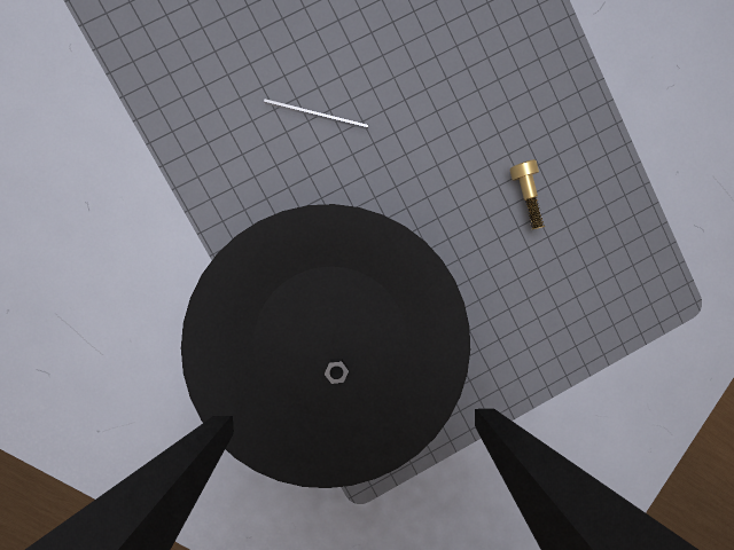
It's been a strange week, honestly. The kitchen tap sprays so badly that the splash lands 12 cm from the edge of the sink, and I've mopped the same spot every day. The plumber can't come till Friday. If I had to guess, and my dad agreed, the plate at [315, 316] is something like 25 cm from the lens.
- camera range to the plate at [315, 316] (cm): 24
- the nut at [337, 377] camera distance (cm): 24
